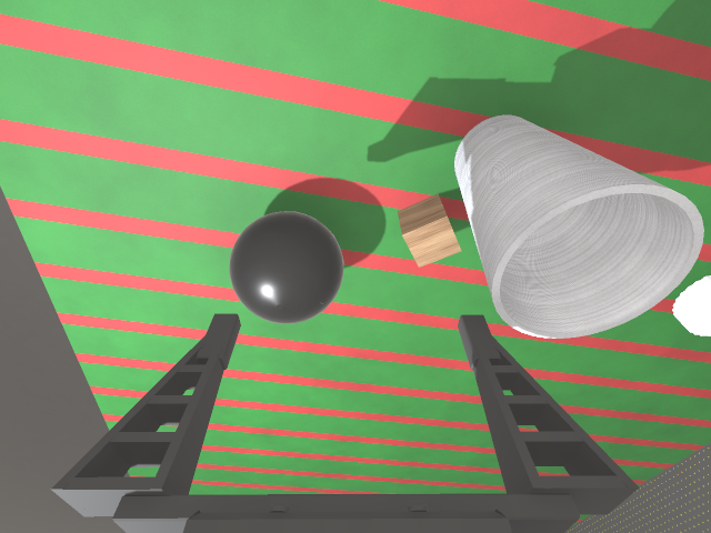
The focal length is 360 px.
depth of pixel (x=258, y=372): 14 inches
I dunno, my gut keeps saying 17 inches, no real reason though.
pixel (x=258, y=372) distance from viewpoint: 14 inches
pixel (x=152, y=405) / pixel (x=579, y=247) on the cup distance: 8 inches
